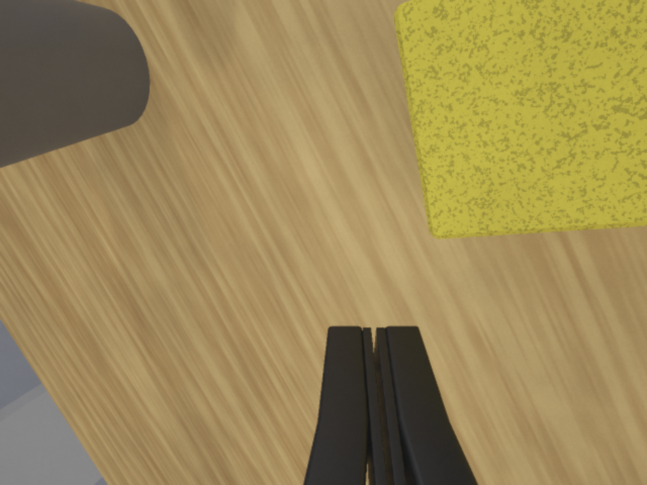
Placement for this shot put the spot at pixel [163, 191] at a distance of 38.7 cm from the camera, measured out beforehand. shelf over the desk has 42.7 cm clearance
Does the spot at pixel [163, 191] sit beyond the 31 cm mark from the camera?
yes

